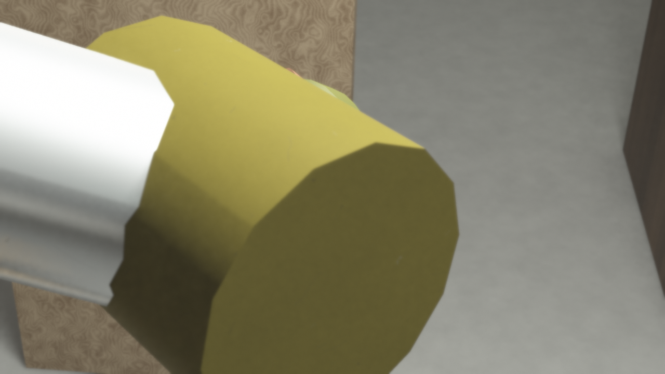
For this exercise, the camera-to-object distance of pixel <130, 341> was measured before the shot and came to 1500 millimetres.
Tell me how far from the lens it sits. 1500 millimetres.
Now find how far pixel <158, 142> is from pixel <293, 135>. 23 millimetres.
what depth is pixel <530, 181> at 2000 millimetres.
